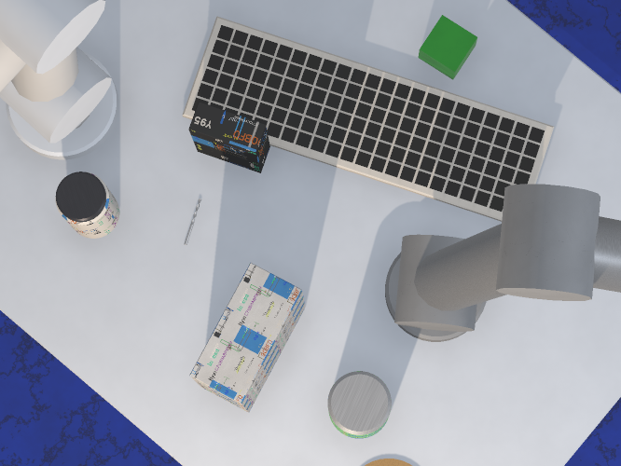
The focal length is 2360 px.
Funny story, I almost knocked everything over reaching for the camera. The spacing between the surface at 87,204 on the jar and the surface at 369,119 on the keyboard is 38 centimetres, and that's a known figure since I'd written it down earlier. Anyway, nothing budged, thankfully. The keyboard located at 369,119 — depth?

The keyboard located at 369,119 is at a depth of 291 centimetres.

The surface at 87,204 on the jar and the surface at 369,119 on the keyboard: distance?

A string stretched from the surface at 87,204 on the jar to the surface at 369,119 on the keyboard would measure 38 centimetres.

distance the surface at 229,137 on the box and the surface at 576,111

The surface at 229,137 on the box and the surface at 576,111 are 46 centimetres apart.

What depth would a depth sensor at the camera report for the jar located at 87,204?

The distance between the lens and the jar located at 87,204 is 276 centimetres.

